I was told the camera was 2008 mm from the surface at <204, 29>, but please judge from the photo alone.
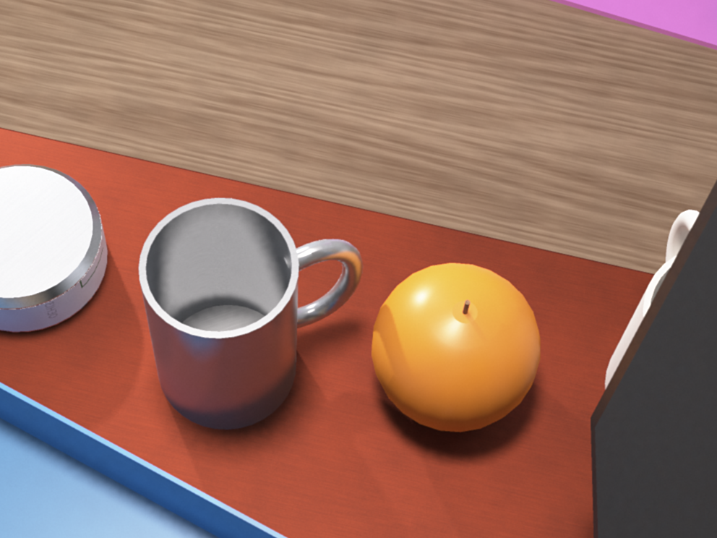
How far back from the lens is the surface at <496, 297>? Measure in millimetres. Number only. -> 641
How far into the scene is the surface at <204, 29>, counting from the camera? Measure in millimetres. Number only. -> 1715
